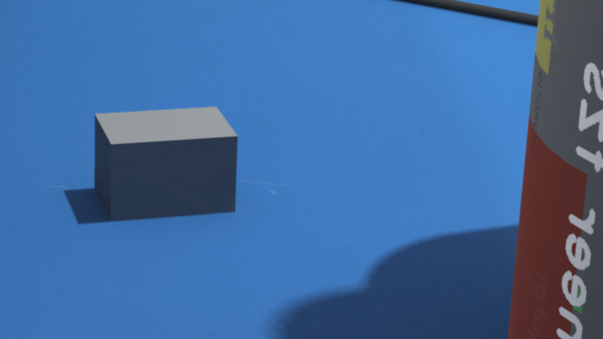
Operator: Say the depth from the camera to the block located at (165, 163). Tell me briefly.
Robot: The block located at (165, 163) sits about 15.6 inches away.
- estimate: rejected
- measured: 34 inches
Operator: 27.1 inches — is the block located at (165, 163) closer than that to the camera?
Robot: Nope
